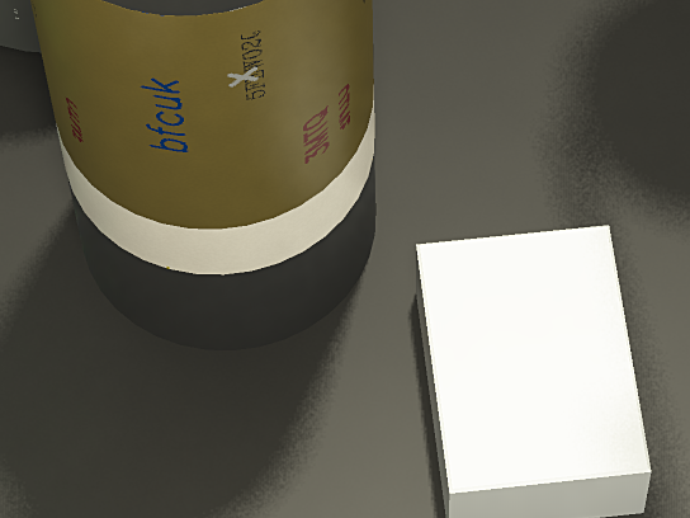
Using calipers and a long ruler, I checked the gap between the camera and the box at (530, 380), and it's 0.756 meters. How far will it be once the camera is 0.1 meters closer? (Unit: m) 0.656 meters
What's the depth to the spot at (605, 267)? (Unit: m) 0.772 meters
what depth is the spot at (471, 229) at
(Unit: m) 0.812 meters
